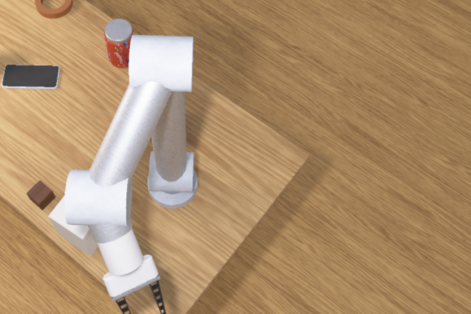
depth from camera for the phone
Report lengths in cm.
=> 191 cm
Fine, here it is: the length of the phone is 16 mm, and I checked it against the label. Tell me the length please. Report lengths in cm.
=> I think there's been a mix-up: it looks like 16 cm, not 16 mm.
